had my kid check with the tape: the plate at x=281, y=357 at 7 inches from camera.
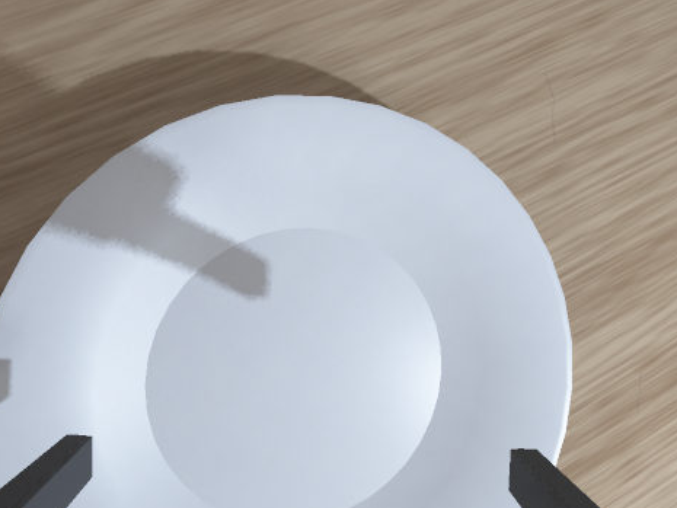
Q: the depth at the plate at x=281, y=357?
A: 7 inches
